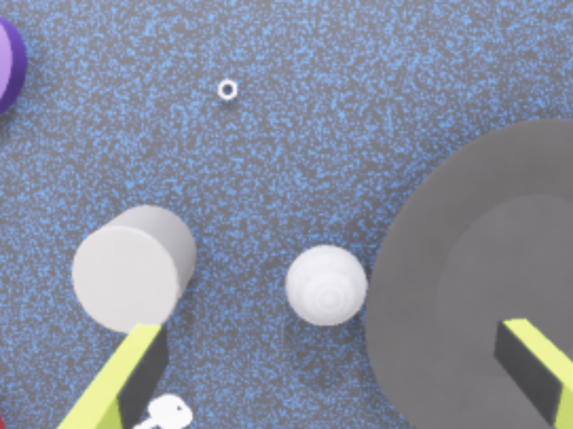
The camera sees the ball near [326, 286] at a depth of 24.3 cm.
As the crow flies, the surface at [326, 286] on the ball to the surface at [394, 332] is 6.2 cm.
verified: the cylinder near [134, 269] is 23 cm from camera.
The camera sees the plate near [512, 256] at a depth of 28.4 cm.
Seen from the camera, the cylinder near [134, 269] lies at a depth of 23 cm.
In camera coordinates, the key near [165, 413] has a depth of 30.4 cm.
